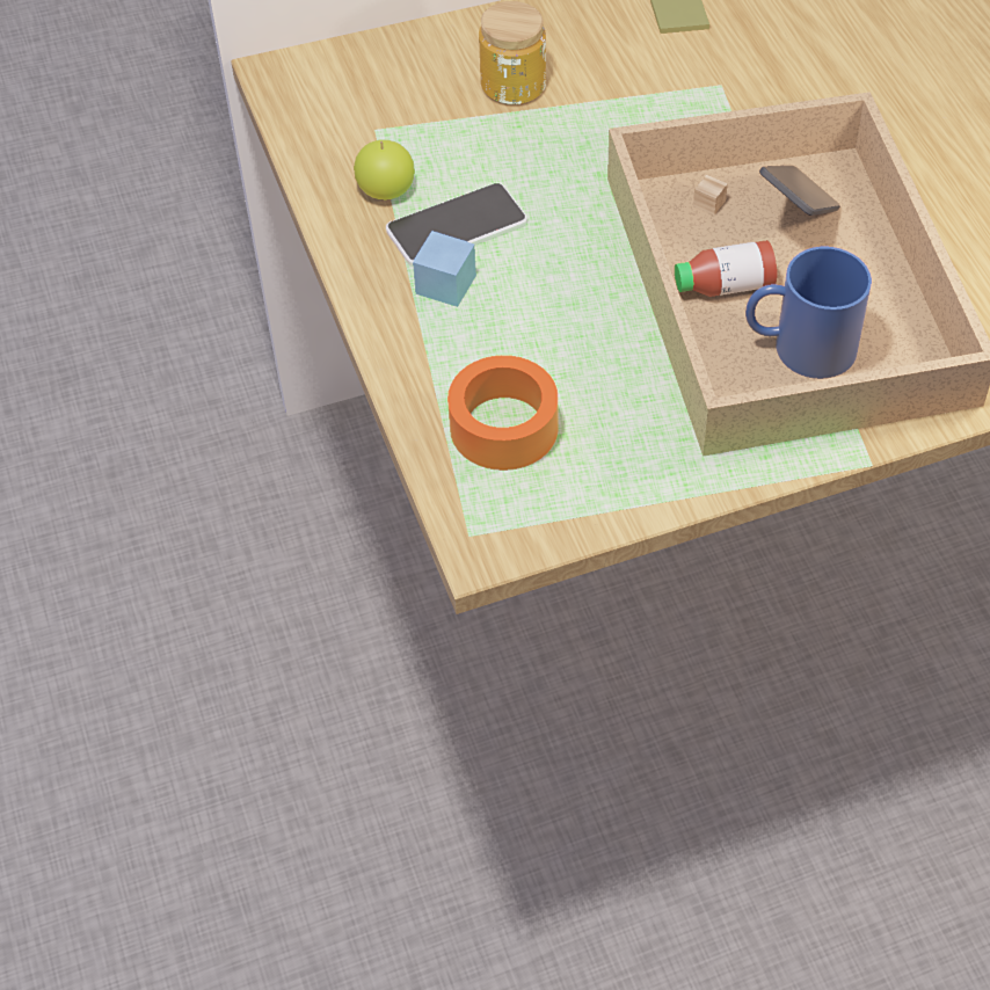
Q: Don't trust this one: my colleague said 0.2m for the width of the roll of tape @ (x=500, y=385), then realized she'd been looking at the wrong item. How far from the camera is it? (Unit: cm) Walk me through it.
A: Physical size ≈ 10.5 cm
Opposite edges: (449, 412), (558, 412)
Size in the image = 558 − 449 = 109 px
Focal length ≈ 1830 px
Distance from the camera = focal length × physical size ÷ size in the image = 1830 × 10.5 ÷ 109 = 176.3 cm
